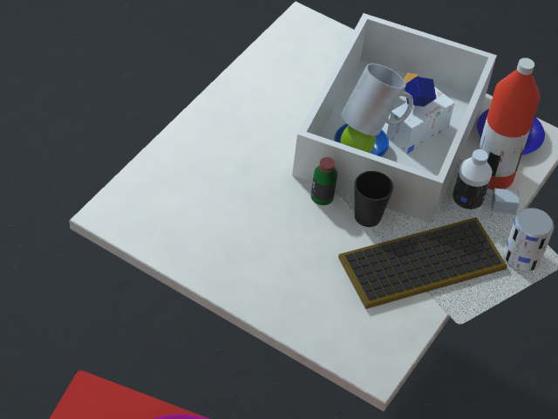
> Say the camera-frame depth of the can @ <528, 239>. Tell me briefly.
The camera is separated from the can @ <528, 239> by 7.9 ft.
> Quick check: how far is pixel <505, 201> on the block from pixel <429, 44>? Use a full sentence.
The segment joining pixel <505, 201> on the block and pixel <429, 44> has a length of 1.3 ft.
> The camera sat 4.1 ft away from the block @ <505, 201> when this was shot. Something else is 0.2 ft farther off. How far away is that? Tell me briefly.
That comes to 4.3 ft.
